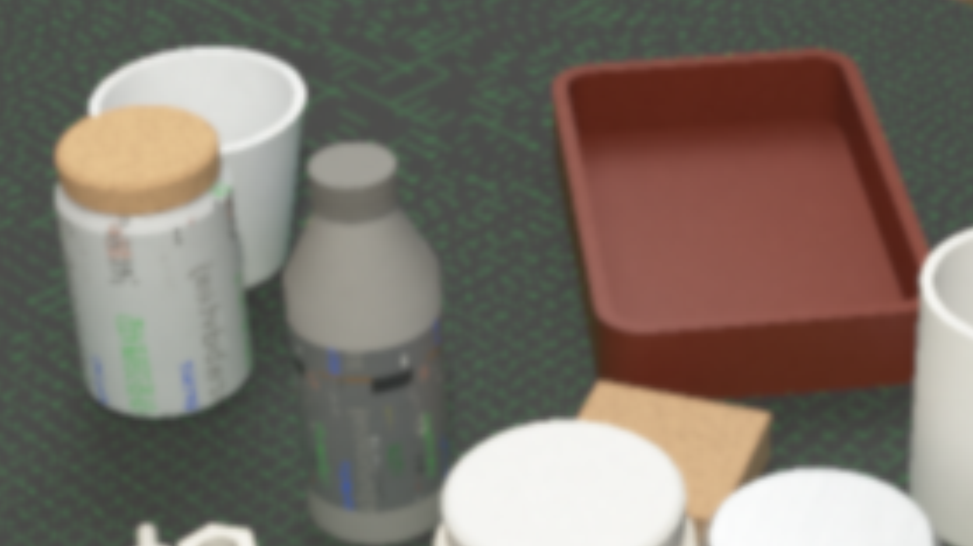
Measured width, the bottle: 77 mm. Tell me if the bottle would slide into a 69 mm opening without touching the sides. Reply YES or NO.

NO.

